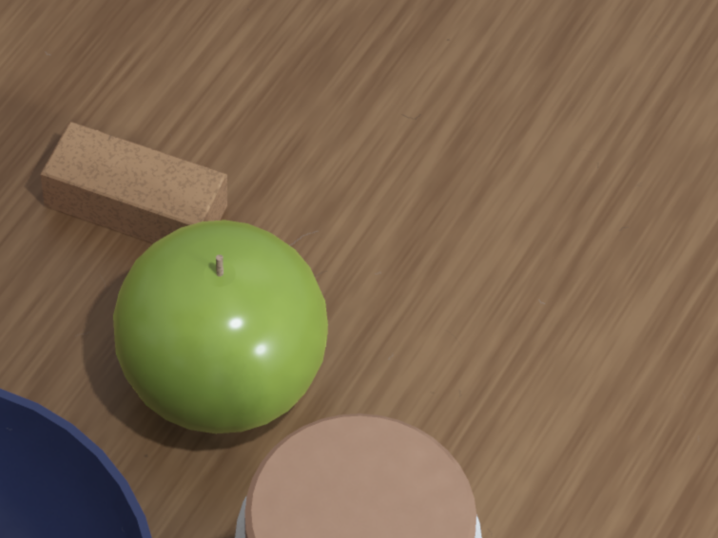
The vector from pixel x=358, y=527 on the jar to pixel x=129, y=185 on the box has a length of 23.1 centimetres.
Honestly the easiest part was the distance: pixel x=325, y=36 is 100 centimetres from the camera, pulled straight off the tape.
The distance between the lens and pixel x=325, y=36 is 100 centimetres.
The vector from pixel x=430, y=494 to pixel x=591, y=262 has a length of 21.3 centimetres.
